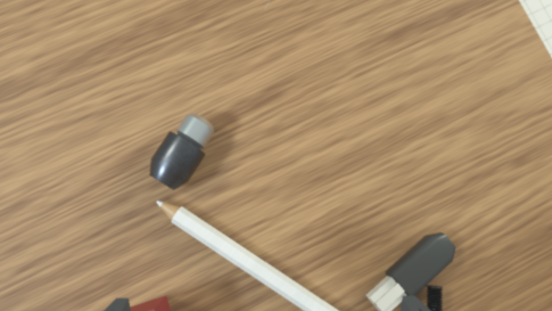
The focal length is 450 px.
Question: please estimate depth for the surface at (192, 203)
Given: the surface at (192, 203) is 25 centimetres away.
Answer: 25 centimetres

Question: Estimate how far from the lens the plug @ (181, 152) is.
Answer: Approximately 23 centimetres

